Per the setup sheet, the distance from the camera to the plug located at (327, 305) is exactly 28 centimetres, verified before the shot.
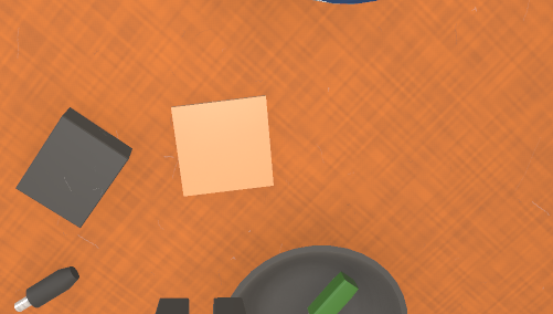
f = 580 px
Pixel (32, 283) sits 27.4 centimetres from the camera.
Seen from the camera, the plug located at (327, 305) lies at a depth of 28 centimetres.
